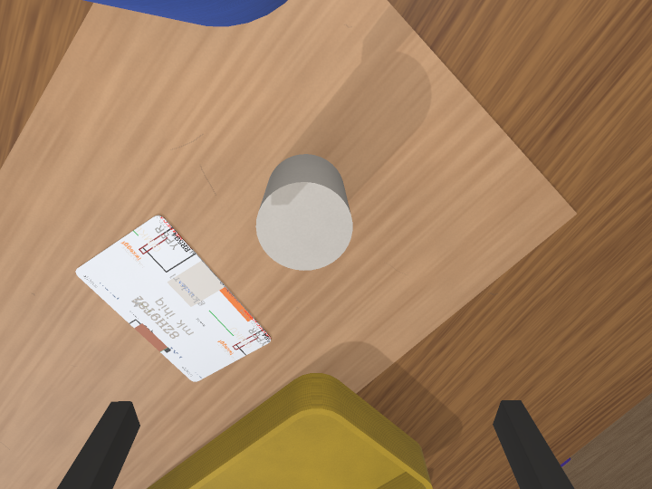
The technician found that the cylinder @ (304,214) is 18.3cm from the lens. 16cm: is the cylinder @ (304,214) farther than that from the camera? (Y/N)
Y

